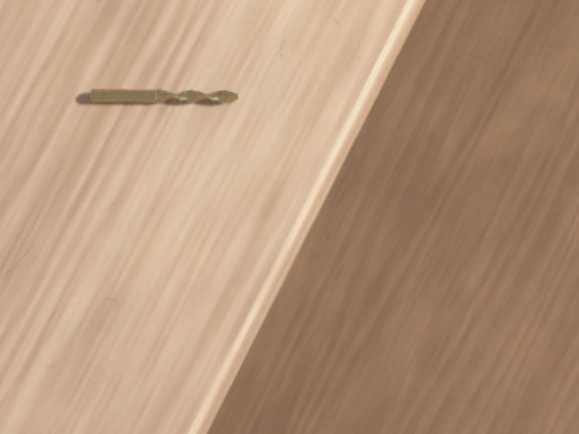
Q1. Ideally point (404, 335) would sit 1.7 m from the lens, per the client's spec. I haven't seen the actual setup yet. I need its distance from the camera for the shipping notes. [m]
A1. 2.16

